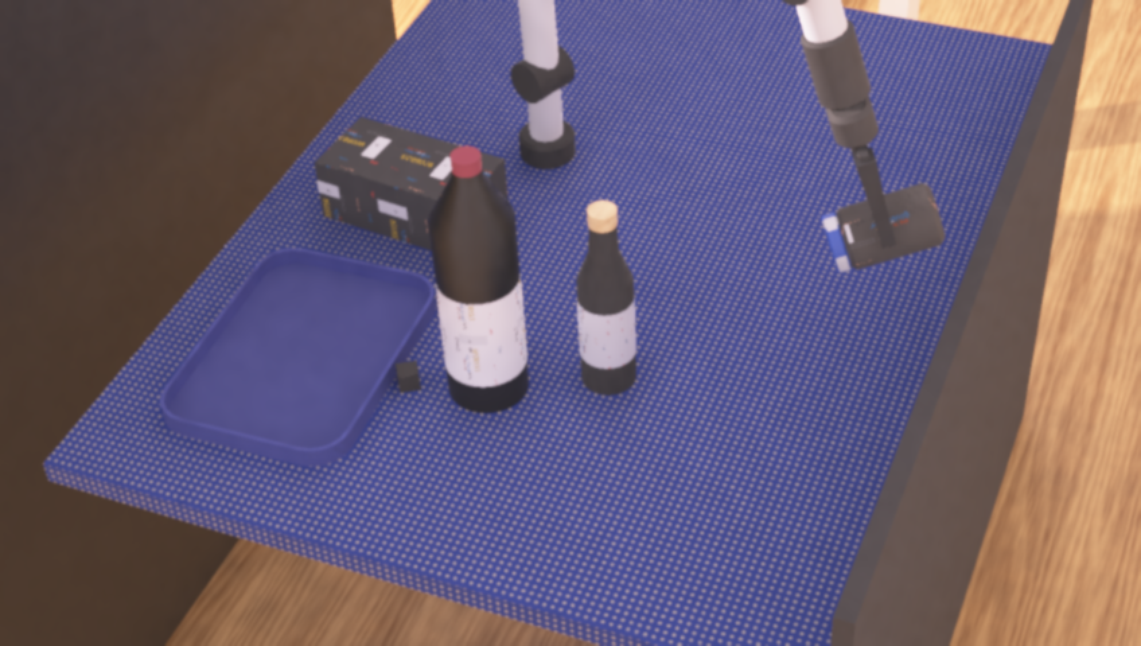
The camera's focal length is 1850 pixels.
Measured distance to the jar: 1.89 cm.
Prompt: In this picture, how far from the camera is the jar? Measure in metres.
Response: I think there's been a mix-up: it looks like 1.89 m, not 1.89 cm.

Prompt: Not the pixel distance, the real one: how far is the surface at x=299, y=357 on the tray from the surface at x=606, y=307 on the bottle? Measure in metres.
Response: about 0.37 m

